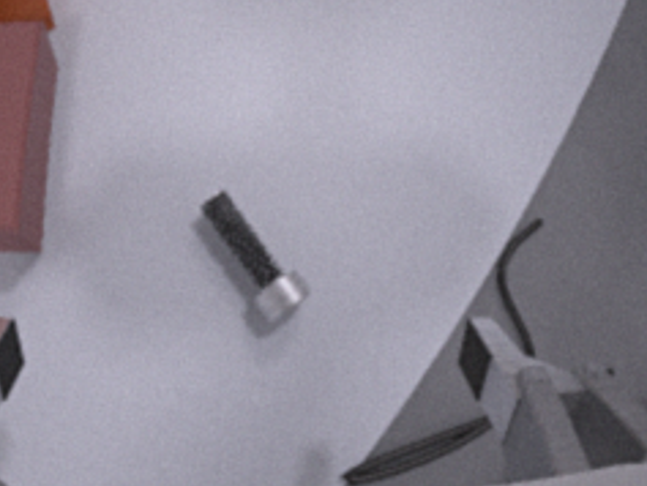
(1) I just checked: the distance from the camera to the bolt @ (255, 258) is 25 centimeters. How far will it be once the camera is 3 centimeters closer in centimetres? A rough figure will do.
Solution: 22 centimeters
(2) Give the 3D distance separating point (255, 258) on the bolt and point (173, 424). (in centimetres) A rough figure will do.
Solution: Approximately 8 centimeters
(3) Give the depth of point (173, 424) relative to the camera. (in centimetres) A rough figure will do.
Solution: Approximately 24 centimeters
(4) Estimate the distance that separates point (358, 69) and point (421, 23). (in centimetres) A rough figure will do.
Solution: Approximately 6 centimeters
